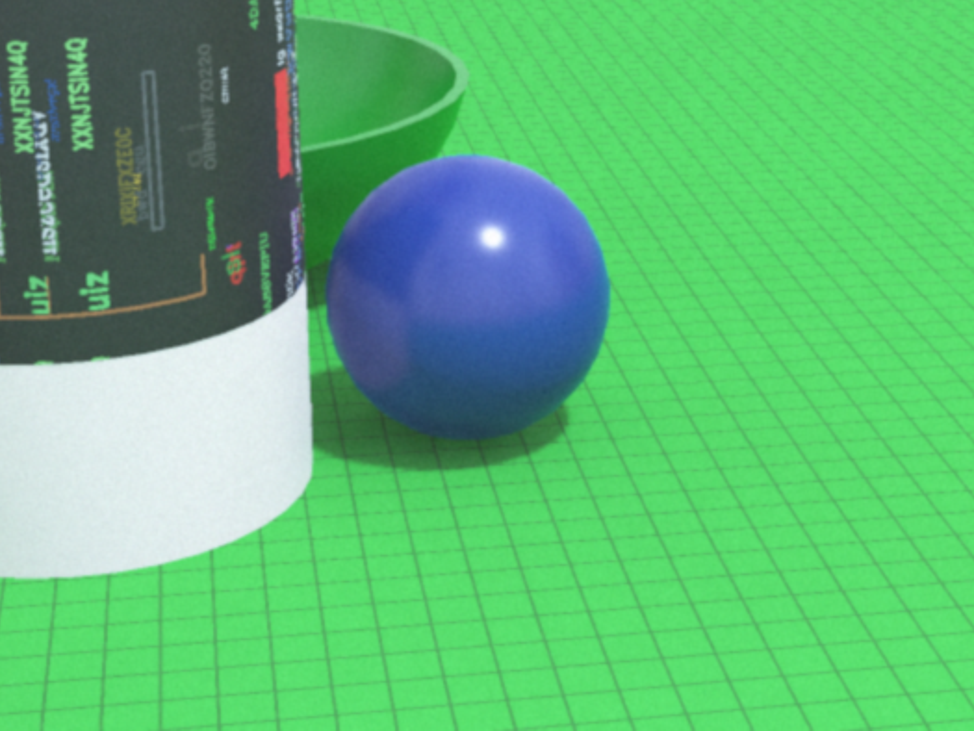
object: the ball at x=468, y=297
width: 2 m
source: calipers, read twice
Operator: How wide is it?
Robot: About 0.05 m, going by the photo. Is 2 m a typo?
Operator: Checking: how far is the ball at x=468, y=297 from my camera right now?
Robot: 0.41 m
